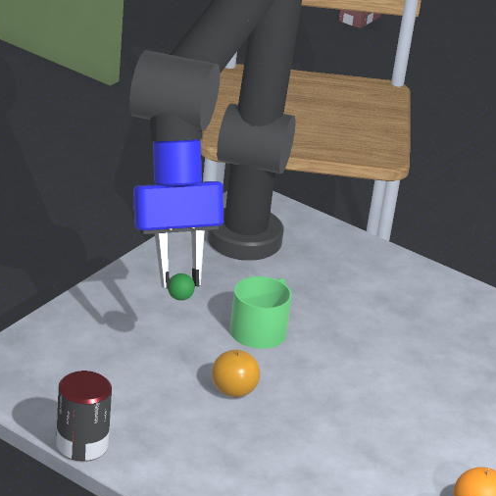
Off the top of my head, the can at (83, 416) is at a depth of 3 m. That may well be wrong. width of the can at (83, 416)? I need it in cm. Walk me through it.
Distance from the camera ≈ 228.2 cm
Edge pixels: (57, 415), (109, 417)
Size in pixels = sqrt((109 - 57)^2 + (417 - 415)^2) = 52 px
Focal length ≈ 1650 px
Physical size = distance from the camera * size in pixels / focal length = 228.2 * 52 / 1650 = 7.2 cm
